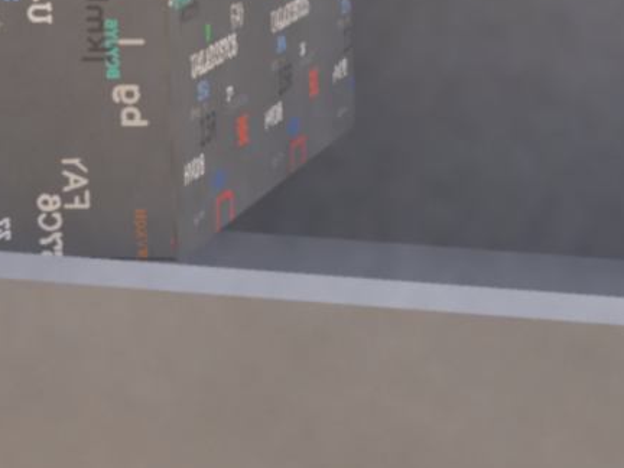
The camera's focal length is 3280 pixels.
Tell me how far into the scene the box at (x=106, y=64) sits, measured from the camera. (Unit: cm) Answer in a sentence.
Seen from the camera, the box at (x=106, y=64) lies at a depth of 71.3 cm.
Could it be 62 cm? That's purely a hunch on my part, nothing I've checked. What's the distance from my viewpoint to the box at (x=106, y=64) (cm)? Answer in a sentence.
The box at (x=106, y=64) is at a depth of 71.3 cm.
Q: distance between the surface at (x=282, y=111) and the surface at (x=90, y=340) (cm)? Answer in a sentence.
The segment joining the surface at (x=282, y=111) and the surface at (x=90, y=340) has a length of 14.2 cm.
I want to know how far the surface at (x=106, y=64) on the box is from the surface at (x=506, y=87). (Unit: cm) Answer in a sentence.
Between the surface at (x=106, y=64) on the box and the surface at (x=506, y=87), the distance is 26.7 cm.
